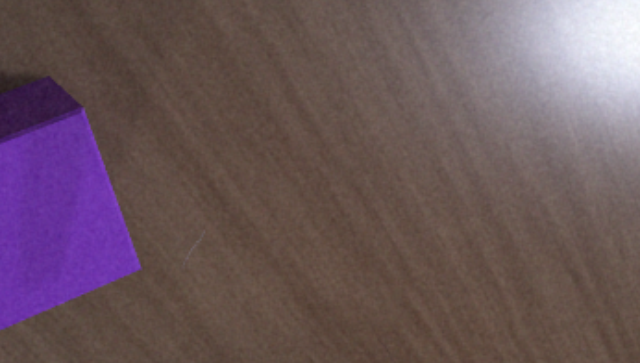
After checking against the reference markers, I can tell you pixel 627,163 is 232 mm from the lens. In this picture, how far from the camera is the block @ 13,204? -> roughly 120 mm
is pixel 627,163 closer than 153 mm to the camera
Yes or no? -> no
